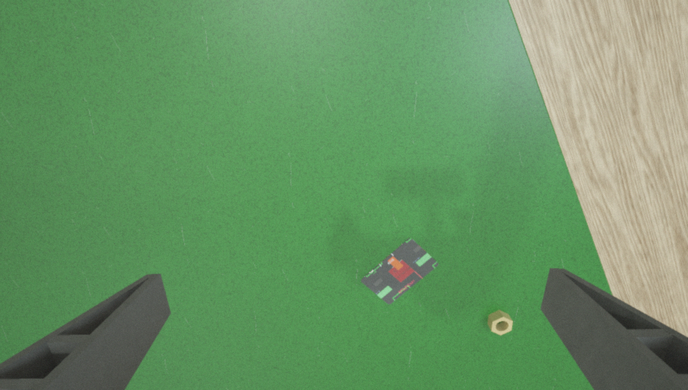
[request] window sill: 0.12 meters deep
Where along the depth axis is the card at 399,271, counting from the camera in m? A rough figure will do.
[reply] 0.44 meters
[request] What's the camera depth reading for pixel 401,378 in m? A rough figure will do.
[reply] 0.5 meters
